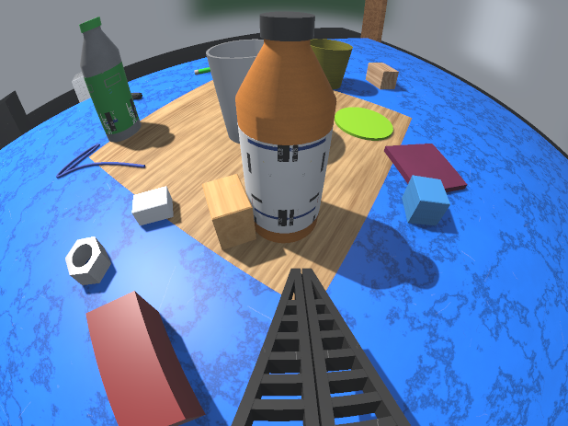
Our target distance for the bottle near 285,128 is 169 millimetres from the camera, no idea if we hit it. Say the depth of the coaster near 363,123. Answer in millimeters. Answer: around 345 millimetres
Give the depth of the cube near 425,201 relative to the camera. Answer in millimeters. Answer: around 212 millimetres
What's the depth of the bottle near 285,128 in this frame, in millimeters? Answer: around 136 millimetres
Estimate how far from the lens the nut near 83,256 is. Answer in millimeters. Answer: around 196 millimetres
